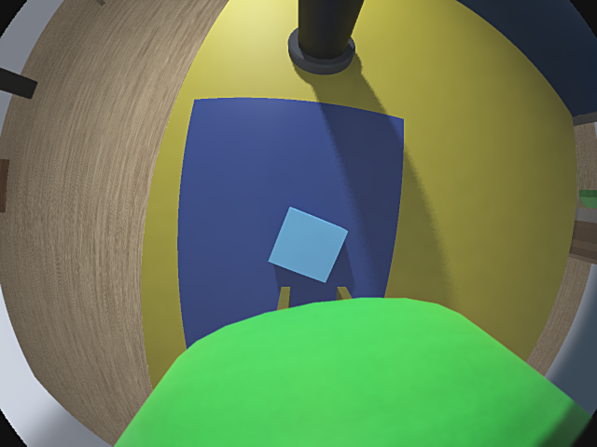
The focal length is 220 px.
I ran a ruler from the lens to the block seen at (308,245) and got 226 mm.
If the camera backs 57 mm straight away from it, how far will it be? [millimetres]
283 mm

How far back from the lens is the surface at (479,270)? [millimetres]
271 mm

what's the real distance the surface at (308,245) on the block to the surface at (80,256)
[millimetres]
1539 mm

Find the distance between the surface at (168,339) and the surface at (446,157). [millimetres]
506 mm

